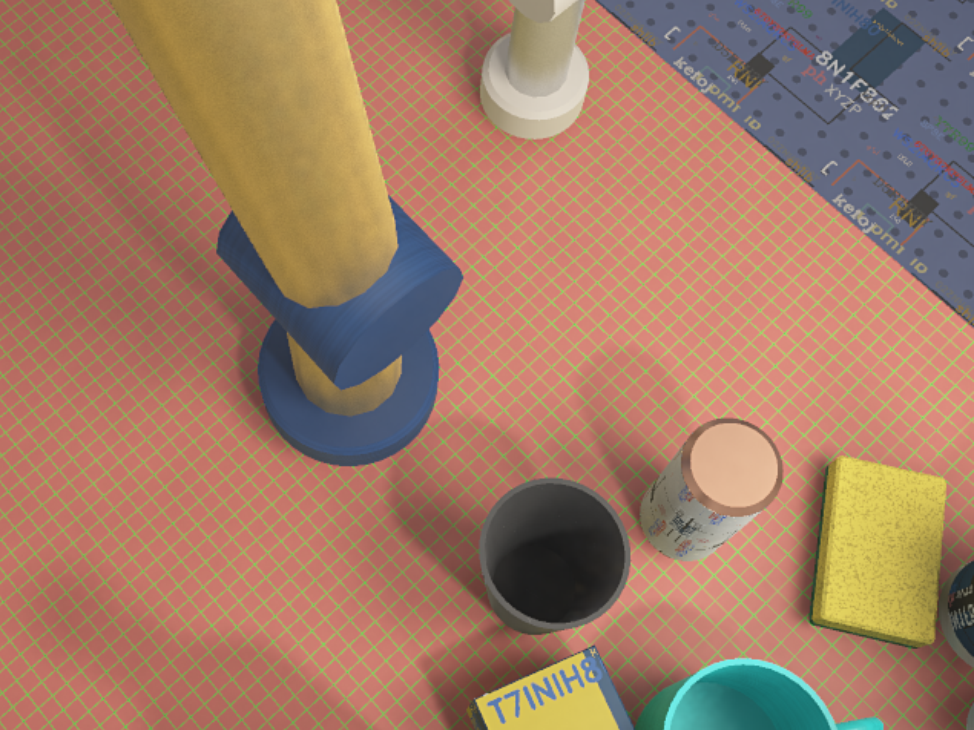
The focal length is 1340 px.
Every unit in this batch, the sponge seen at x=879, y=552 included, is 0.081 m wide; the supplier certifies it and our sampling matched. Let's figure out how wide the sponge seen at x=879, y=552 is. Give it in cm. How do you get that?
True size = 8.1 cm (as stated)
No estimate is needed, so the answer is 8.1 cm.
